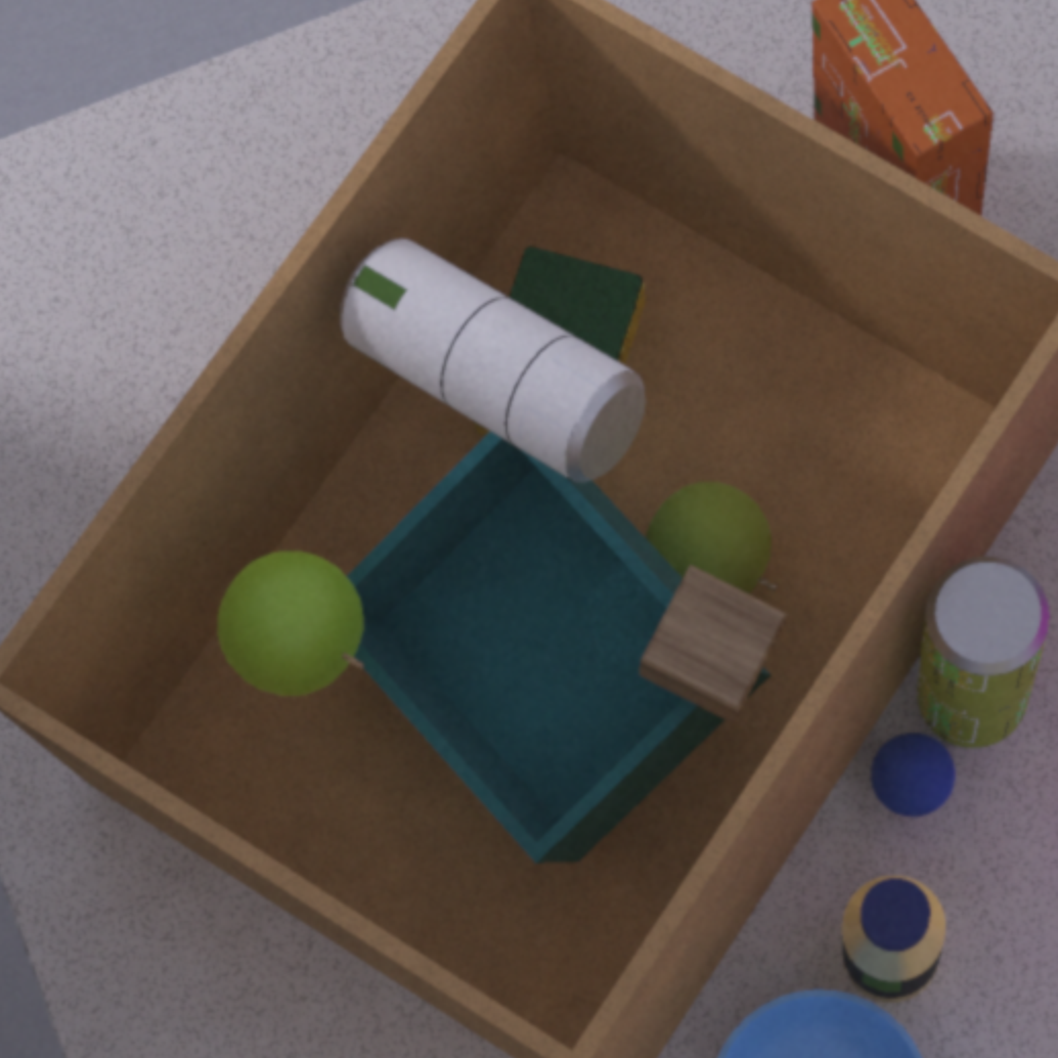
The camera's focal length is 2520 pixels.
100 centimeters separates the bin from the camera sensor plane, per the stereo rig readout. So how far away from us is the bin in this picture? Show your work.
Distance from the camera ≈ 100.0 cm, as given
Answer: 100.0 cm
